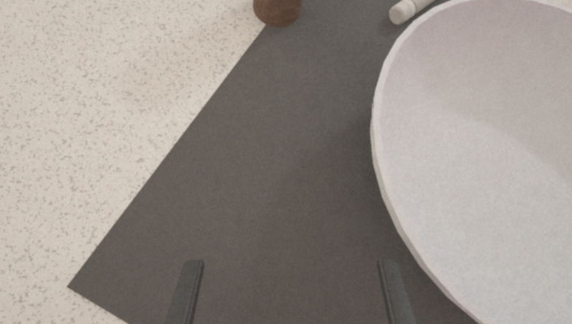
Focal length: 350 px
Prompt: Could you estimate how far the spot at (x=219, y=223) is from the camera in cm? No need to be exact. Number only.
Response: 16

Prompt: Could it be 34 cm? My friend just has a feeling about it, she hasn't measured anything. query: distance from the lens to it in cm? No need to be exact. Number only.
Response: 16

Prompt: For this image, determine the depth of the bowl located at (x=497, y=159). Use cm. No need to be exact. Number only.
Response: 19

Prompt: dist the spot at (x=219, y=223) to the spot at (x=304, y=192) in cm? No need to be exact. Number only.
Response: 4

